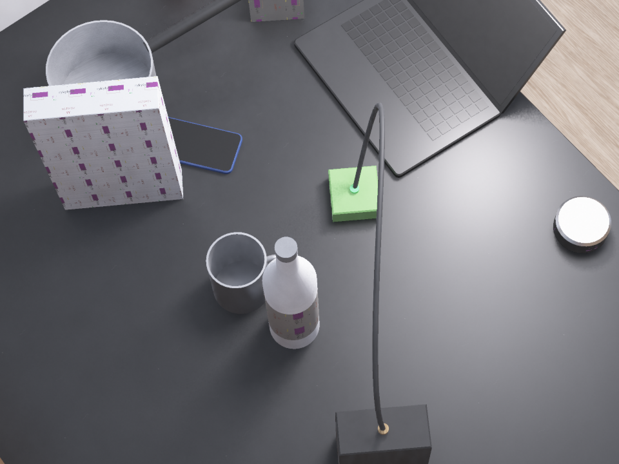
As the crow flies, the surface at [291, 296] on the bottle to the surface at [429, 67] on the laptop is 0.55 meters.
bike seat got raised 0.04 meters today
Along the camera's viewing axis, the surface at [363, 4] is 2.21 meters out.
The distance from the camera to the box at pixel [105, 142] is 1.9 meters.
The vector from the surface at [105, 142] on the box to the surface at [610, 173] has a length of 1.59 meters.
